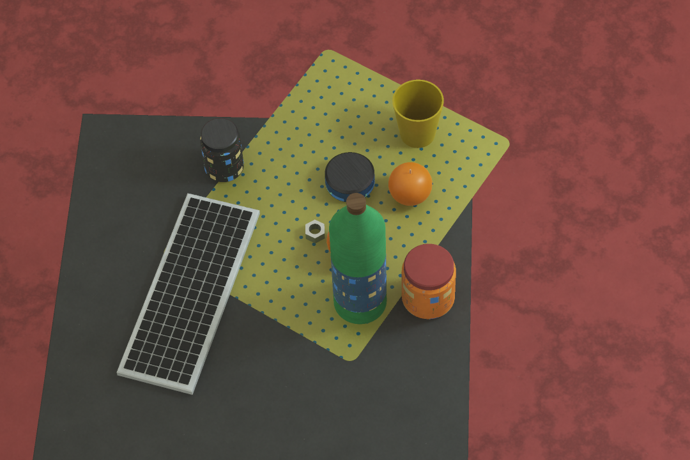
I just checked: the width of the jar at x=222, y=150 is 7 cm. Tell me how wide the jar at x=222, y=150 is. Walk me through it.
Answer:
Physical span ≈ 7.0 cm (from the question)
There's nothing to calculate: the width is 7.0 cm.
